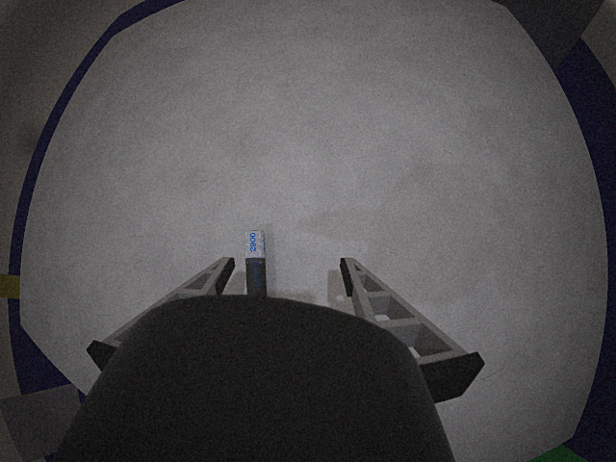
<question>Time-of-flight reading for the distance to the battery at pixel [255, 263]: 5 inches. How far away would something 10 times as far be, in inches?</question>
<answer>50 inches</answer>
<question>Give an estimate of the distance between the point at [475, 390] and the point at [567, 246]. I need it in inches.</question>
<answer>about 5.2 inches</answer>
